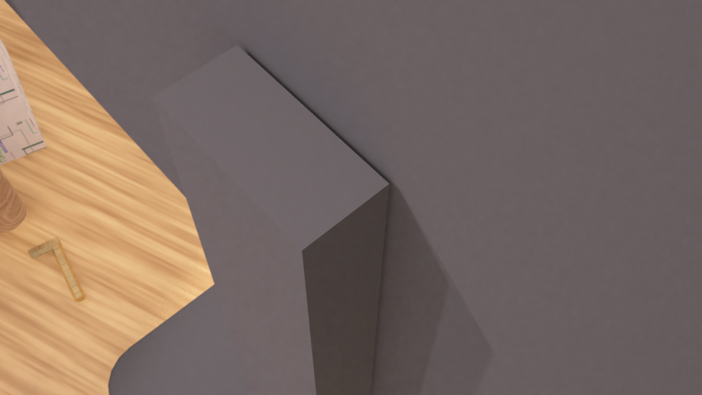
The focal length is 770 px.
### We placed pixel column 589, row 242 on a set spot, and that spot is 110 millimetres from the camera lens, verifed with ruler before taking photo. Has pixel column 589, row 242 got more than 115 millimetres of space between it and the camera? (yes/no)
no

